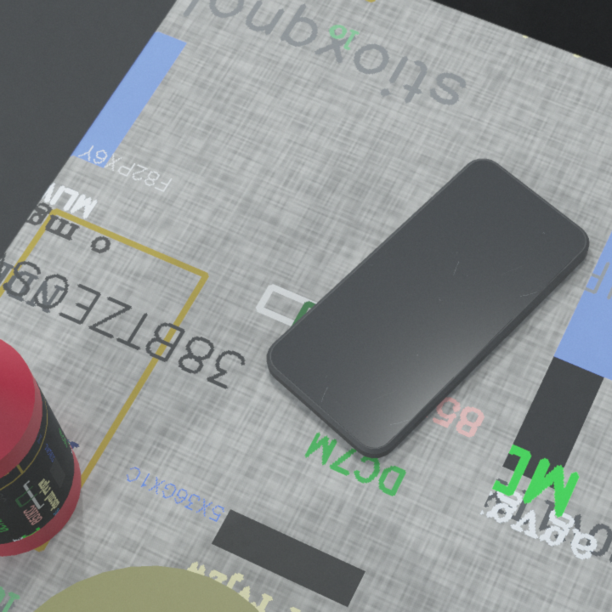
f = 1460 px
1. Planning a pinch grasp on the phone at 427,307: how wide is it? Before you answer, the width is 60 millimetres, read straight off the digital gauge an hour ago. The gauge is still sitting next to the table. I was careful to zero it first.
60 millimetres wide.
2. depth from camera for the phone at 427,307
The camera is 541 millimetres from the phone at 427,307.
